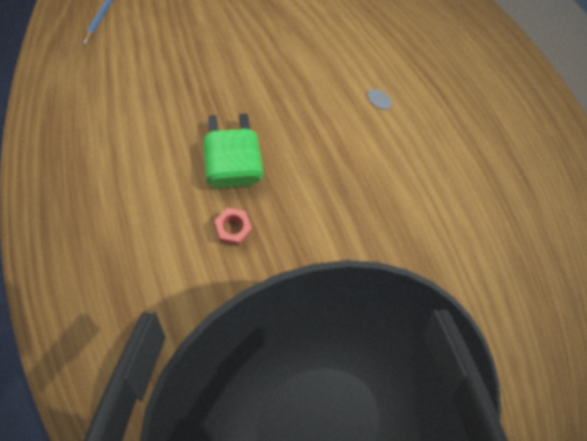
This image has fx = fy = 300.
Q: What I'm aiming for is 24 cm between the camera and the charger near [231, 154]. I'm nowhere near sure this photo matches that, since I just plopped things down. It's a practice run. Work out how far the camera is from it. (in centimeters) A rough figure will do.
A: 18 cm
